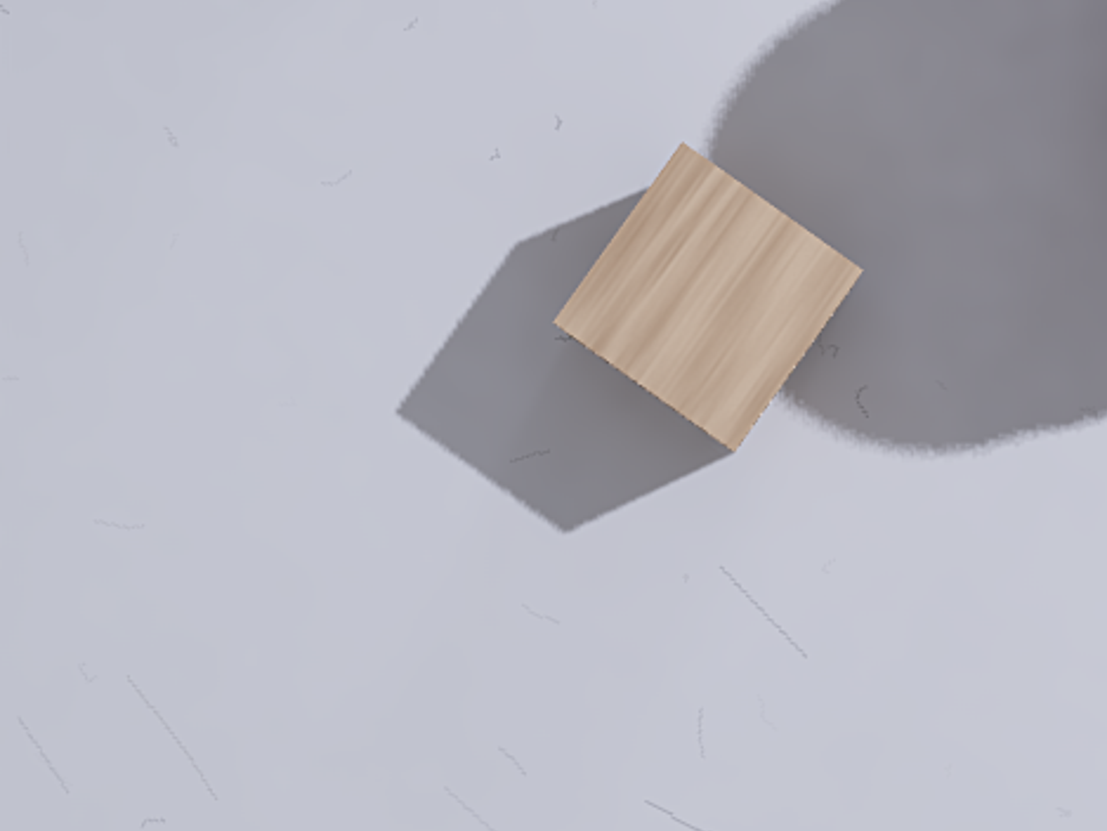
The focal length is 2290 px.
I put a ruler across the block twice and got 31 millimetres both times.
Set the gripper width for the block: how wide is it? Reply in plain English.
I'll go with the given 31 millimetres.
